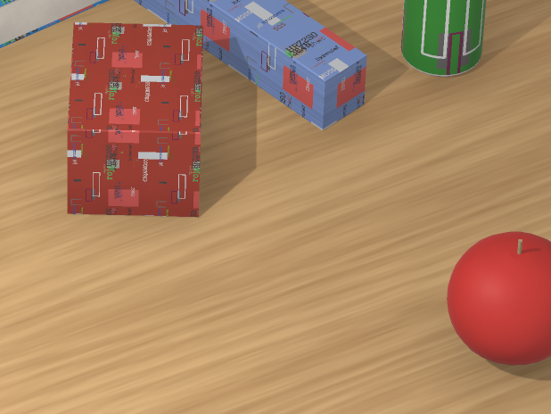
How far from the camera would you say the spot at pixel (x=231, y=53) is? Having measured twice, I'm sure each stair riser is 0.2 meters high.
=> 2.78 meters, roughly.
